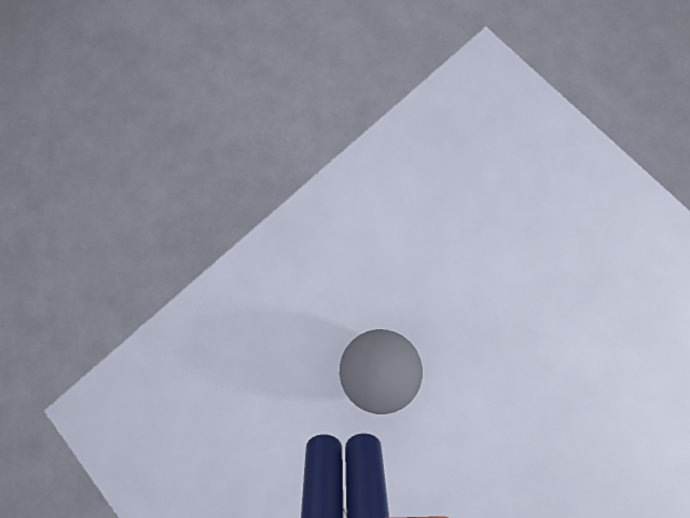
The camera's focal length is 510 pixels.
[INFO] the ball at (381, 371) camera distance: 37.7 cm
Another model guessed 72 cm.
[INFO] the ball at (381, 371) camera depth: 37.7 cm
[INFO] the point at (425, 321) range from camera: 44.7 cm
